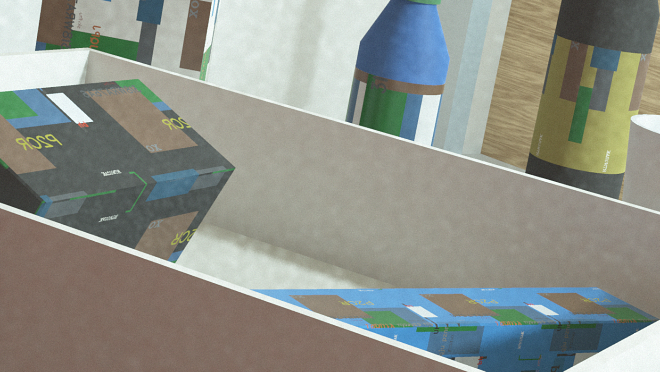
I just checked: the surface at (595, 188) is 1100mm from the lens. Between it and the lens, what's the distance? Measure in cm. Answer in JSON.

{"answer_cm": 110}

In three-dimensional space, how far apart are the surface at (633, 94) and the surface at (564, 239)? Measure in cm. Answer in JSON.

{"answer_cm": 26.6}

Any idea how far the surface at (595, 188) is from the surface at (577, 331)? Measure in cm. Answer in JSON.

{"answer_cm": 36.4}

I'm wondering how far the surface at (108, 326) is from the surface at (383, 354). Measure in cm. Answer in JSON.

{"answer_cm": 10.9}

